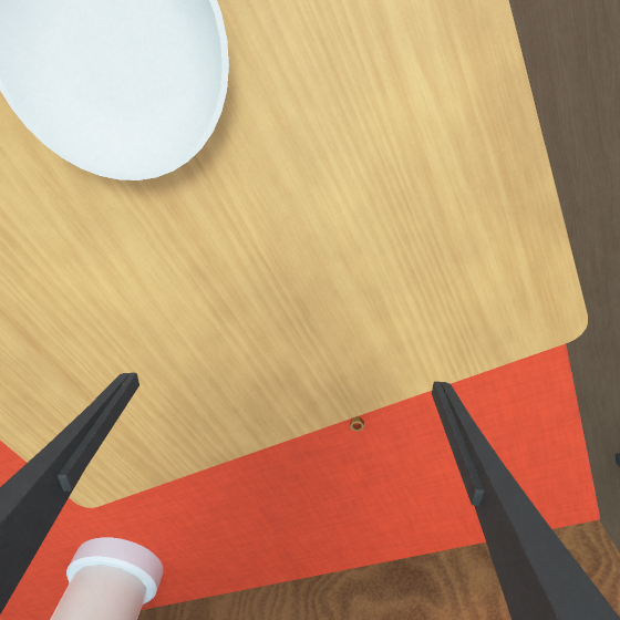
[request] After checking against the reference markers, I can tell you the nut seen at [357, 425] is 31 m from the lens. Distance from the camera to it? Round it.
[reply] I think there's been a mix-up: it looks like 31 cm, not 31 m.
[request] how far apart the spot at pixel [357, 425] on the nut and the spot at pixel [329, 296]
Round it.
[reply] Roughly 11 cm.
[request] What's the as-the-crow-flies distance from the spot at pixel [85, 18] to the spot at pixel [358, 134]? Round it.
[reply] It comes to 14 cm.
